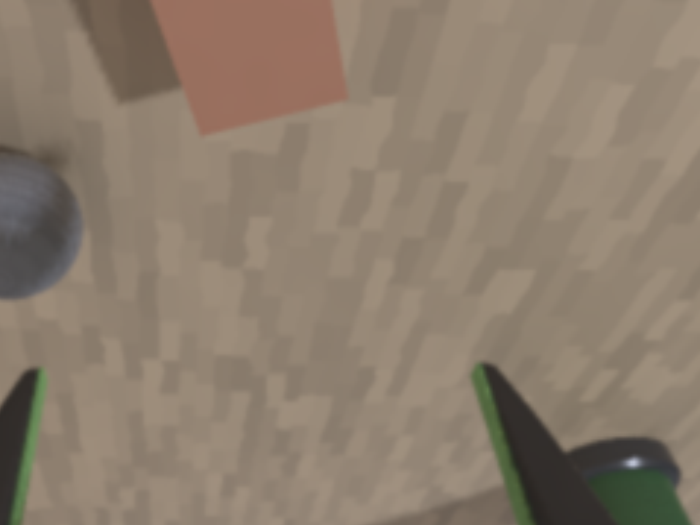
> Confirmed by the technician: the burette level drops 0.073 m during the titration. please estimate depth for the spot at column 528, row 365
I'd say 0.428 m.
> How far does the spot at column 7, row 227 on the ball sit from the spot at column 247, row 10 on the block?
It's about 0.113 m.
